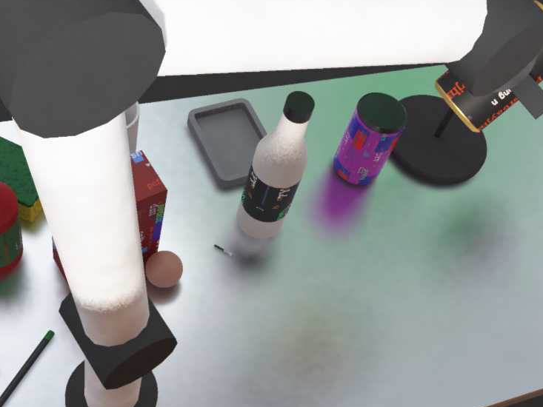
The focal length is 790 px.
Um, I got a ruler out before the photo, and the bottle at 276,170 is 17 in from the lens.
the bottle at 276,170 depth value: 17 in.
